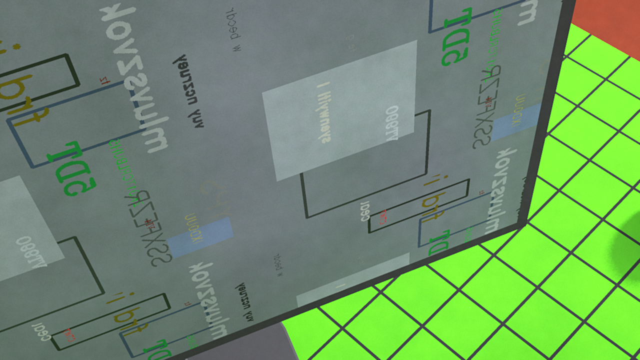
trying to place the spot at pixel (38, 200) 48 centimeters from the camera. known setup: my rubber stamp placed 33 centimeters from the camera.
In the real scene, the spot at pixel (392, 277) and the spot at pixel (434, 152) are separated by 13 centimeters, point to point.
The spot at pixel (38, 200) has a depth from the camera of 43 centimeters.
